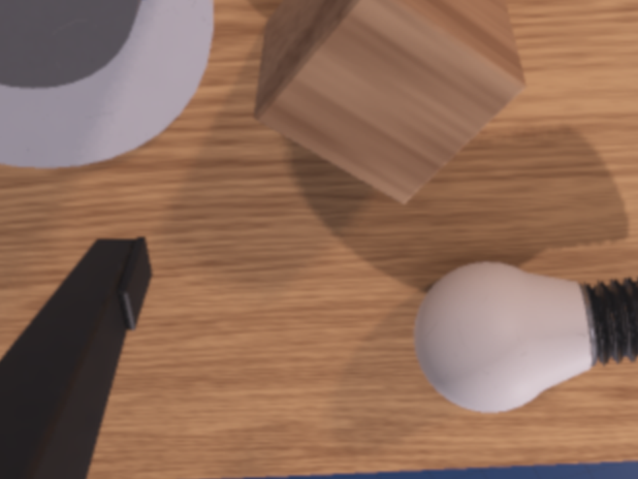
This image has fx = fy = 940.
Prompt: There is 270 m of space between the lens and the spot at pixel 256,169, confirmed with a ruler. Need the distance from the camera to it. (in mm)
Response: Roughly 268 mm. The 270 m figure must have the wrong number or unit.

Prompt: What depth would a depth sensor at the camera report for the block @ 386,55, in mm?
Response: 192 mm

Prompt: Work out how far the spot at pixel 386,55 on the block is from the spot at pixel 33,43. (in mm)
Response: 91 mm

